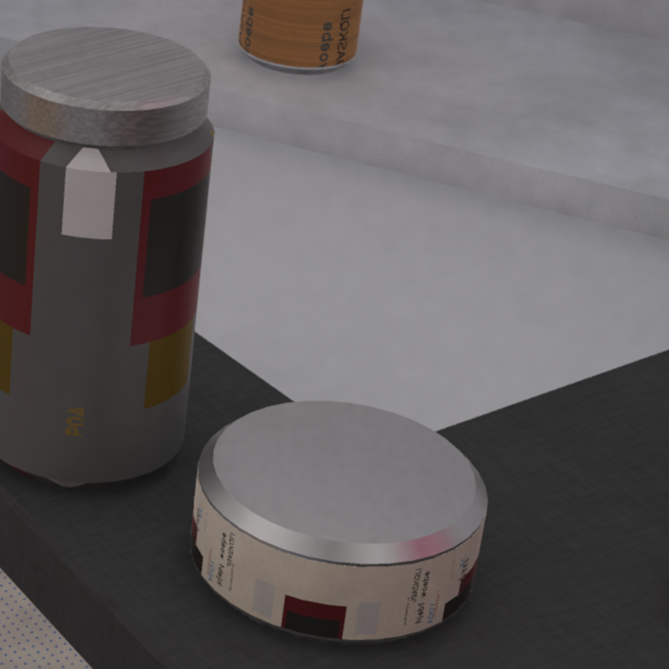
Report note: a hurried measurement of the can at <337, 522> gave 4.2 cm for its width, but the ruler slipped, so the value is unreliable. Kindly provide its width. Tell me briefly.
Close to 8.2 cm.
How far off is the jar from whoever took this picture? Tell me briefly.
Roughly 62.5 cm.
